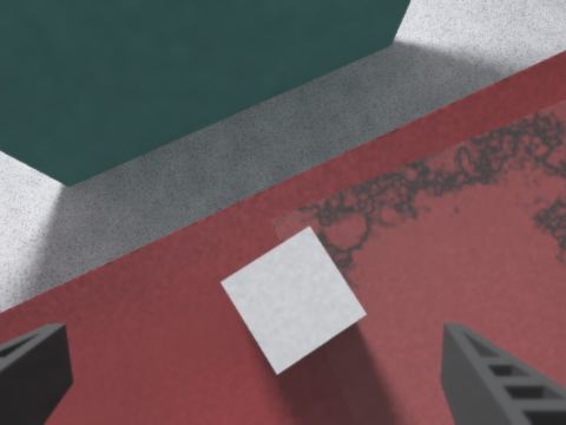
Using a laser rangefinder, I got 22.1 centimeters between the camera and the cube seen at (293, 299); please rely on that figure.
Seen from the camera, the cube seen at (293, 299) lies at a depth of 22.1 centimeters.
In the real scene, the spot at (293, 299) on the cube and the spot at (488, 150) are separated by 14.9 centimeters, point to point.
